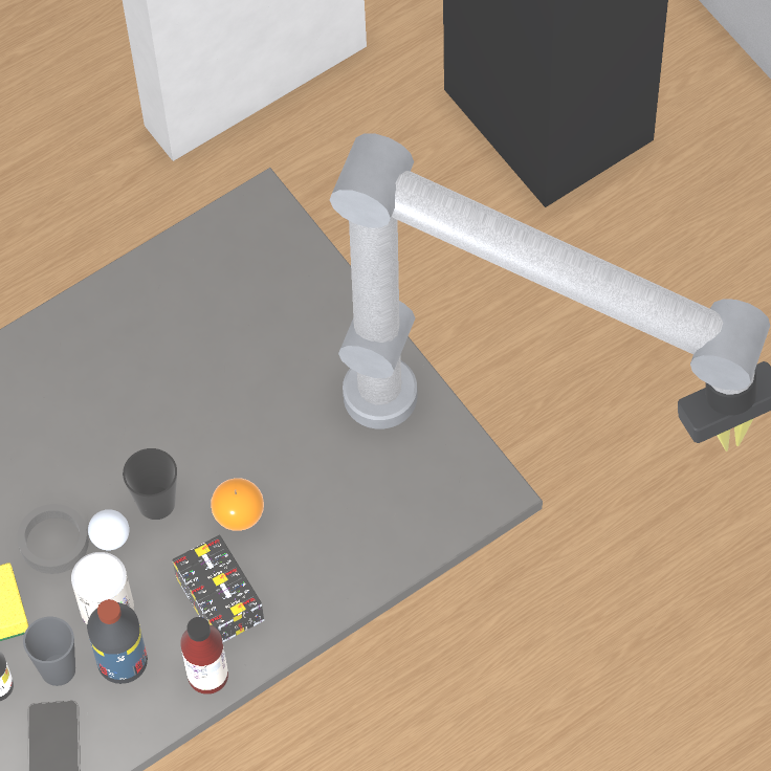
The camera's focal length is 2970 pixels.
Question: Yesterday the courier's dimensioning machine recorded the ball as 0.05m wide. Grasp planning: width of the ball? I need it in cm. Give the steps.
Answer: Real span ≈ 5.0 cm (given)
Answer: 5.0 cm
